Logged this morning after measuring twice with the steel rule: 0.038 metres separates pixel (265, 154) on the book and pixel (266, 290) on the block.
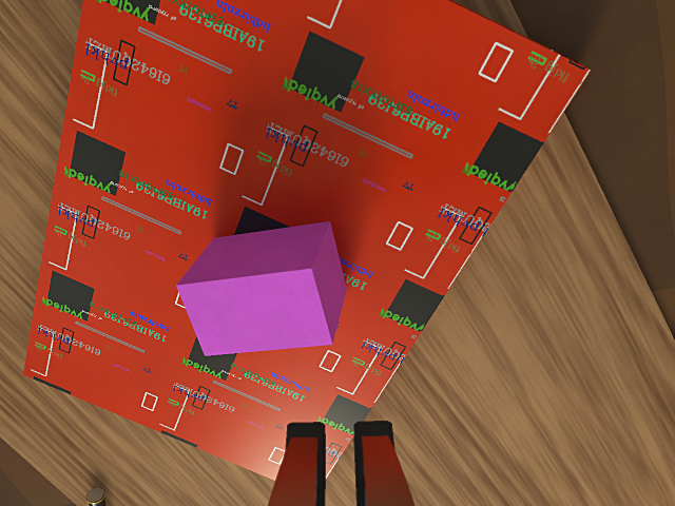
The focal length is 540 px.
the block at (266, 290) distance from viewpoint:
0.134 metres
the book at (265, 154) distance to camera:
0.147 metres
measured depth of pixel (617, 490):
0.196 metres
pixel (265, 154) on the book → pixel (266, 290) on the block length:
0.038 metres
